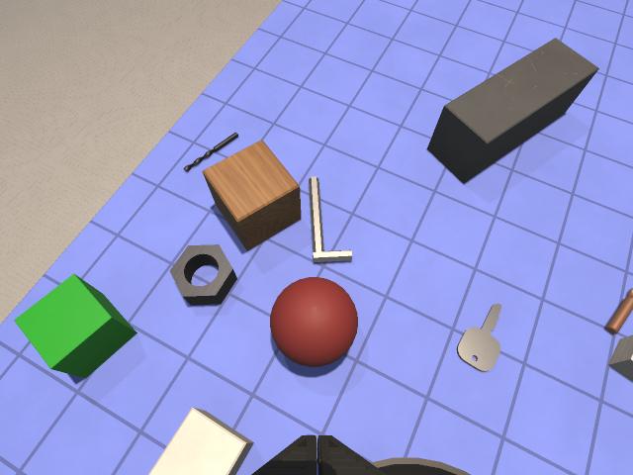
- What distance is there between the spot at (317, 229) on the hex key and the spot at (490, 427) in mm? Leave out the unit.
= 178
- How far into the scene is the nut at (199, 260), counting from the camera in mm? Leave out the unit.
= 303
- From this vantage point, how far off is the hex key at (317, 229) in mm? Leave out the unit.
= 319
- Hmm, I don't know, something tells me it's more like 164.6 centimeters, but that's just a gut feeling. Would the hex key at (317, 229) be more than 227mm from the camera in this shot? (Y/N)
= Y.
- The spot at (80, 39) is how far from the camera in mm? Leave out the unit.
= 1649
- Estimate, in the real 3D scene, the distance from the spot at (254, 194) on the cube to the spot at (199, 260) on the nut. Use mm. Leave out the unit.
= 67
